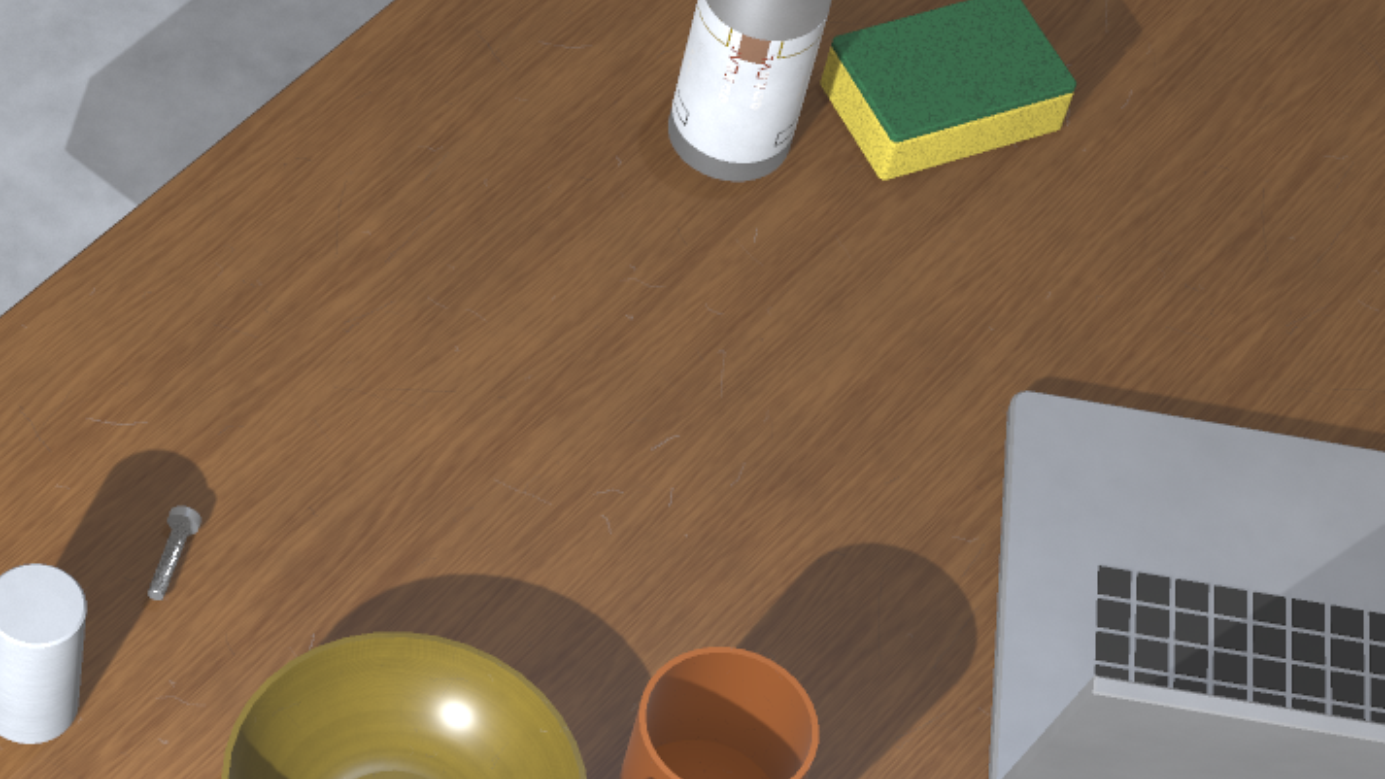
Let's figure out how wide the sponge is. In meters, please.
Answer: 0.08 metres.
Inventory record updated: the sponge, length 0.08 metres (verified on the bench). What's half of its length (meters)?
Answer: 0.04 metres.
